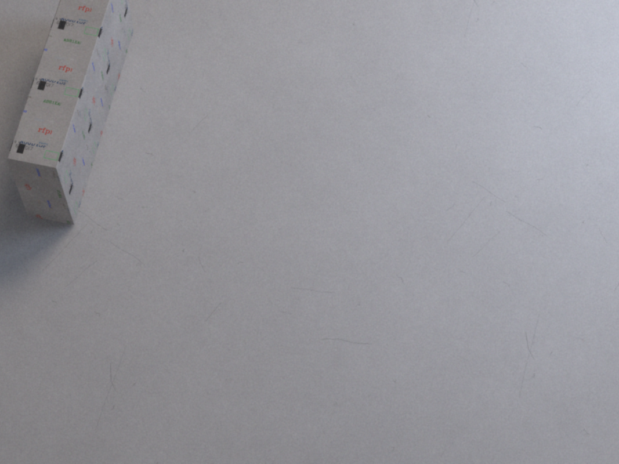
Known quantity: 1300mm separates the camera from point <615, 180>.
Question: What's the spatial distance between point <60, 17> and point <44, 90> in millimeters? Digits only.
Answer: 74

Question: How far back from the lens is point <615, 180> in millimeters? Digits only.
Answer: 1300

